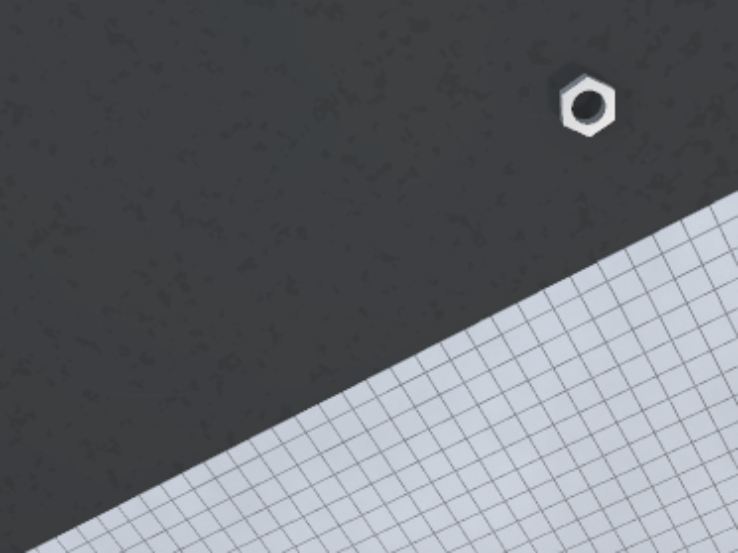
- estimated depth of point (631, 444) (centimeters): 36.2
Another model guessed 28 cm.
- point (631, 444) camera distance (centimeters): 36.2
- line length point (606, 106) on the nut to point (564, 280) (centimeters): 6.1
